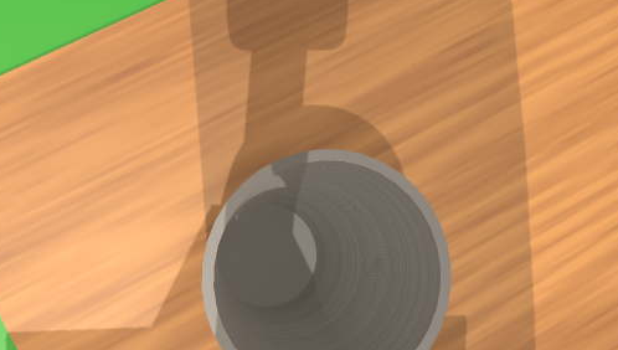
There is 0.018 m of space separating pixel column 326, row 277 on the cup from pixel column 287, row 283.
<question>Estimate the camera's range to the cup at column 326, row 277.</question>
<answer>about 0.235 m</answer>
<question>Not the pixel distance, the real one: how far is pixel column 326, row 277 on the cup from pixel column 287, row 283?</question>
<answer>0.018 m</answer>
